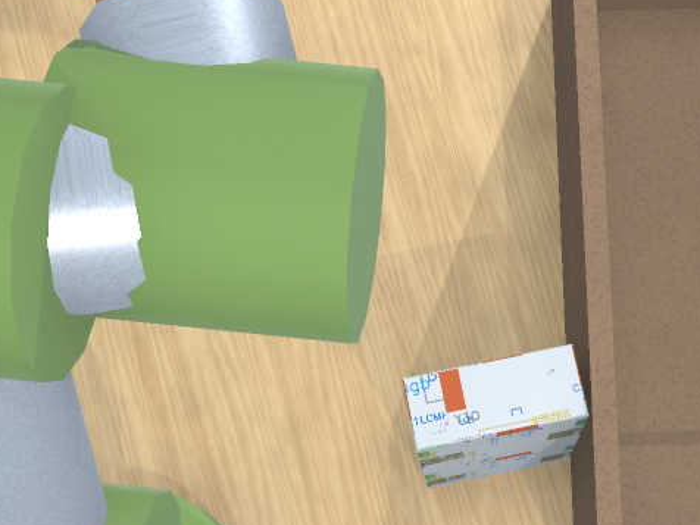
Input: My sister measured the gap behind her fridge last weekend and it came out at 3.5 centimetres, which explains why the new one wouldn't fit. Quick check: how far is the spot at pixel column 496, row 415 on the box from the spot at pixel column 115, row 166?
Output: They're about 28.6 centimetres apart.
